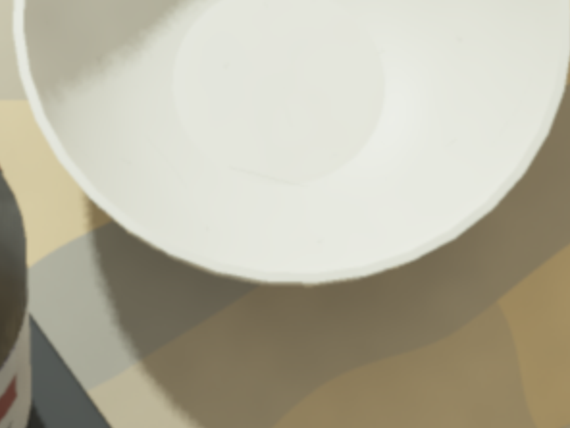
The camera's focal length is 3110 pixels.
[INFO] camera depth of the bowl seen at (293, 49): 104.5 cm
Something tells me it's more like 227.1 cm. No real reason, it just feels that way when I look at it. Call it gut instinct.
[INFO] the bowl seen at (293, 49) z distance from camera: 104.5 cm
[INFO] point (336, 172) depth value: 103.2 cm
